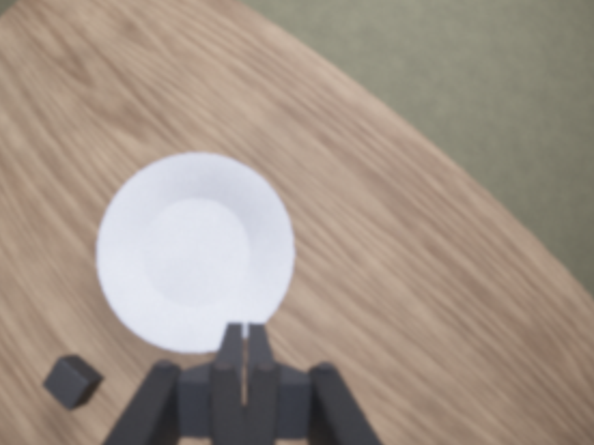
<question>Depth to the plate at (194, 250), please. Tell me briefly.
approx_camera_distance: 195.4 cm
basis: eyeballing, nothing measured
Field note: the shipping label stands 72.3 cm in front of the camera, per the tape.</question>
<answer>About 32.9 cm from the camera.</answer>
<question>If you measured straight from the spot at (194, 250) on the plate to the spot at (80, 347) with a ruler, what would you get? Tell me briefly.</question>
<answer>That's roughly 14 cm.</answer>
